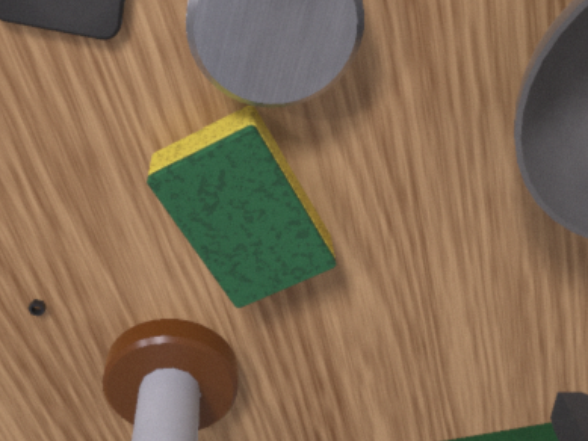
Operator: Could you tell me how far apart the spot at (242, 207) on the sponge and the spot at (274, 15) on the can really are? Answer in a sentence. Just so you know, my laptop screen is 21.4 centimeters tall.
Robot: I get 11 centimeters.
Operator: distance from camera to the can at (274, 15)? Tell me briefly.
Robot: Looks like 35 centimeters.
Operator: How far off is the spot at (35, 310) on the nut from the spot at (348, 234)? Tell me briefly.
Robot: Straight line: 20.6 centimeters.
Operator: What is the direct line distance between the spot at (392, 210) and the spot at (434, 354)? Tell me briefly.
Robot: About 12.1 centimeters apart.
